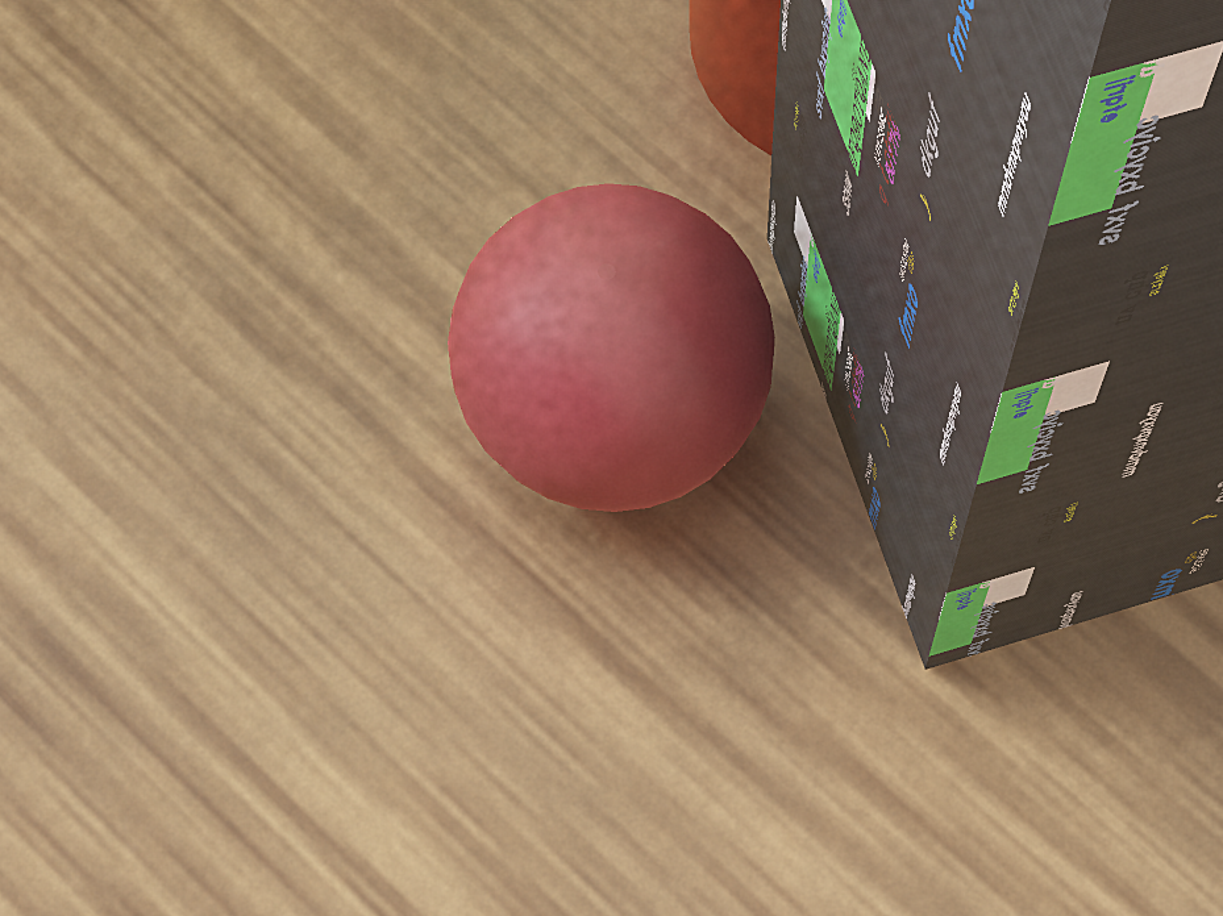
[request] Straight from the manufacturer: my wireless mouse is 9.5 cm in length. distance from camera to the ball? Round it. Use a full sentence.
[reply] The ball has a depth from the camera of 28 cm.
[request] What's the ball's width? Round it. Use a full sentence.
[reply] The width of the ball is 4 cm.
